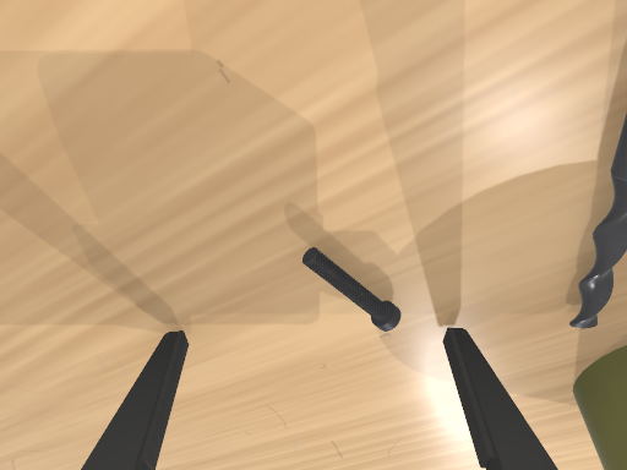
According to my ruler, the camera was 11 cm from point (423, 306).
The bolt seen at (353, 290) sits 9.7 cm from the camera.
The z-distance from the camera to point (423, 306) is 11 cm.
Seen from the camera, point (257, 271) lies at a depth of 10.1 cm.
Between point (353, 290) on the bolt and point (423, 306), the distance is 2.6 cm.
